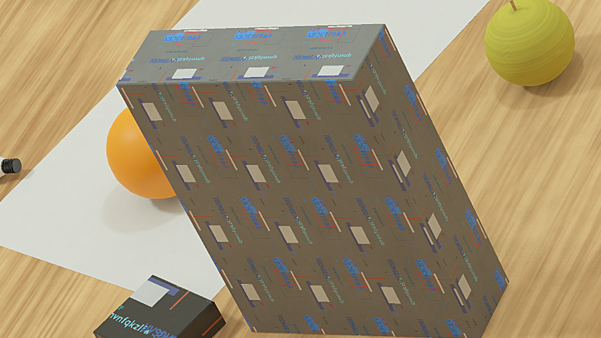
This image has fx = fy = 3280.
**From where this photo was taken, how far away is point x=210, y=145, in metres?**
Approx. 2.2 m.

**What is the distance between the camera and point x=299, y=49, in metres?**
Approx. 2.1 m.

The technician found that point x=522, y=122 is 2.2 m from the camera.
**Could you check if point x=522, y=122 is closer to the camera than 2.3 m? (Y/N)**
Y.

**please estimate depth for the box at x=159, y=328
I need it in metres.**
Approx. 2.1 m.

